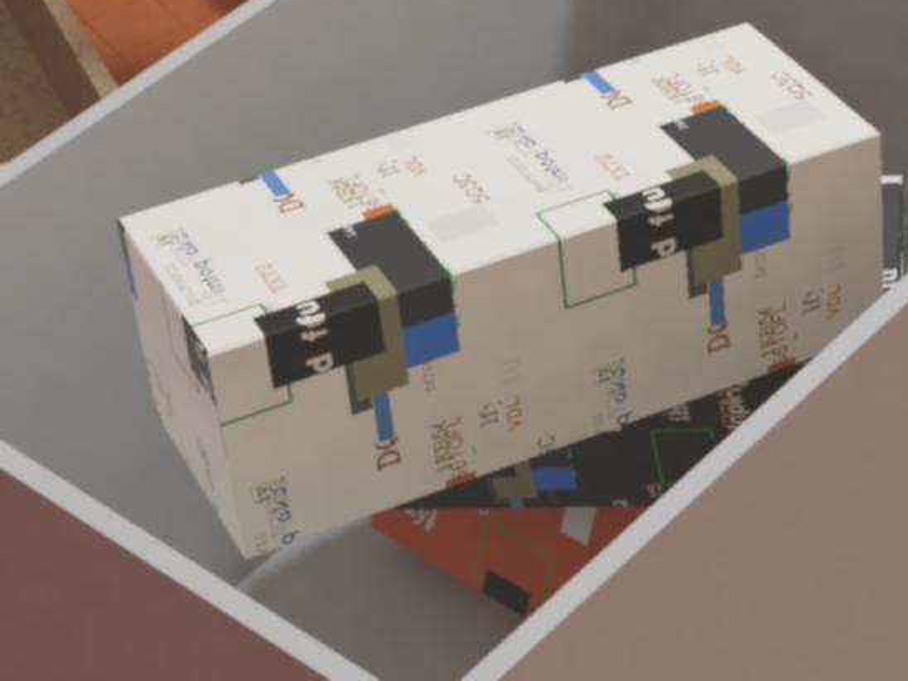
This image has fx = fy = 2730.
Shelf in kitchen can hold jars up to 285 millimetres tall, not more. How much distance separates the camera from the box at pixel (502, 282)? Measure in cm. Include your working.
Real size ~ 10.5 cm
Opposite edges: (467, 111), (571, 443)
Apparent size = sqrt((571 - 467)**2 + (443 - 111)**2) = 348 px
Distance = focal length * real size / apparent size = 2730 * 10.5 / 348 = 82.4 cm
